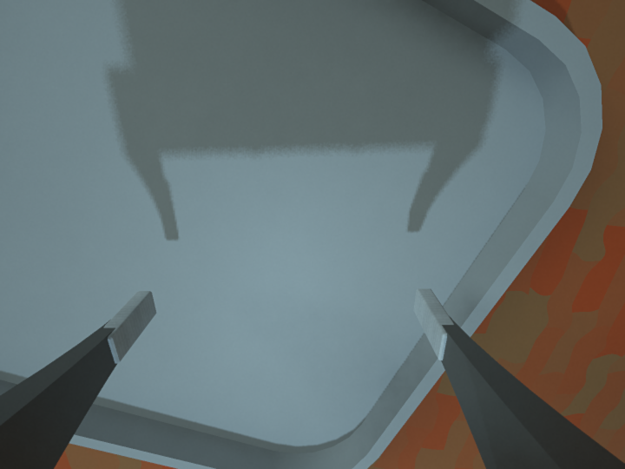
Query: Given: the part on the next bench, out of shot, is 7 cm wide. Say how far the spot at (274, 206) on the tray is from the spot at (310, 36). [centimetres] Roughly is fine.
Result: 6
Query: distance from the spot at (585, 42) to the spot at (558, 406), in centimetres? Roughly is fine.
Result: 20
